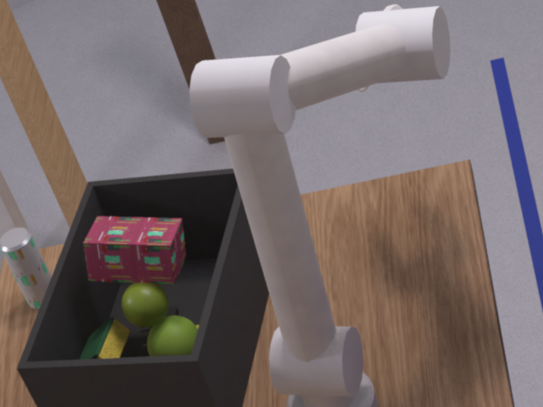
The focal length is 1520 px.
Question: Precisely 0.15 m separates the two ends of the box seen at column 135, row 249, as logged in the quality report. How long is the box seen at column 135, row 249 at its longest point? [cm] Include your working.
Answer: True size = 15.0 cm (given)
There's nothing to calculate: the length is 15.0 cm.
